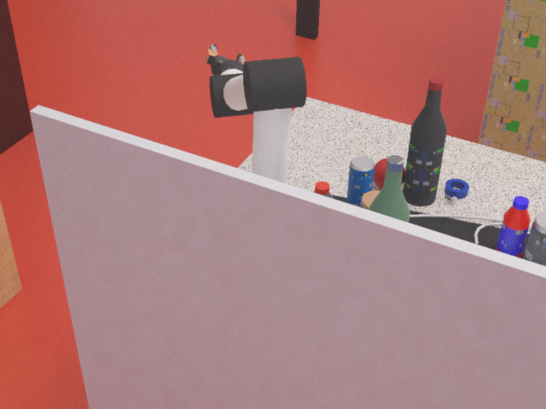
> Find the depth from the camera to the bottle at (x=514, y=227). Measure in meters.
Approx. 1.66 meters
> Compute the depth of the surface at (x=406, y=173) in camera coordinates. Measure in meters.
Approx. 1.83 meters
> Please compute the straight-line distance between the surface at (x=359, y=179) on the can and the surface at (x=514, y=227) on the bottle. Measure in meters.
Approx. 0.33 meters
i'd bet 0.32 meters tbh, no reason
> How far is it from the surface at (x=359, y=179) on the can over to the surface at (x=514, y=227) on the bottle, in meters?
Approx. 0.33 meters
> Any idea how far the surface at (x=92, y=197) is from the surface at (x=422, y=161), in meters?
Approx. 0.78 meters
